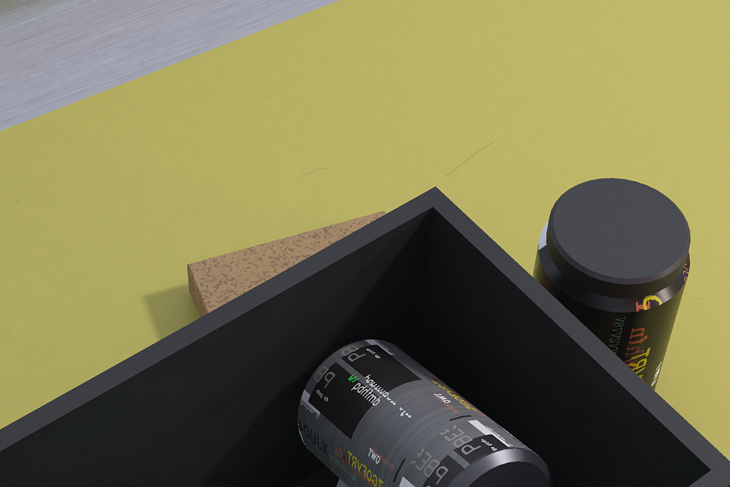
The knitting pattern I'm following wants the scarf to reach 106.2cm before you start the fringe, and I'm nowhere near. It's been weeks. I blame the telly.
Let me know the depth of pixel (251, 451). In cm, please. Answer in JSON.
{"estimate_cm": 78.6}
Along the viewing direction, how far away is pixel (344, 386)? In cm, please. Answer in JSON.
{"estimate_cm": 73.8}
